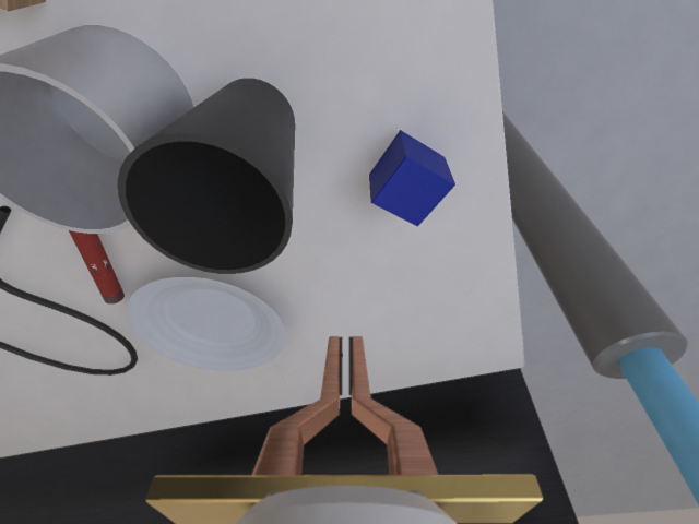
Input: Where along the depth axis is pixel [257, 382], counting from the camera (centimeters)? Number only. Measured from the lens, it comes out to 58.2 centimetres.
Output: 58.2
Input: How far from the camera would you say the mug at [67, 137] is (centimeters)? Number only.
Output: 28.7
